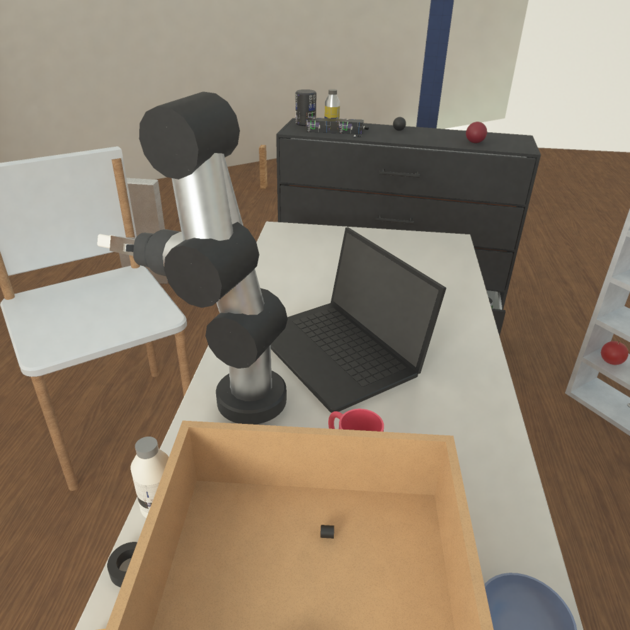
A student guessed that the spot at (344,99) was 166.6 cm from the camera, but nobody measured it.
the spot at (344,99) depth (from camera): 438.6 cm
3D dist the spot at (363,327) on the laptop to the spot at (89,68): 296.4 cm
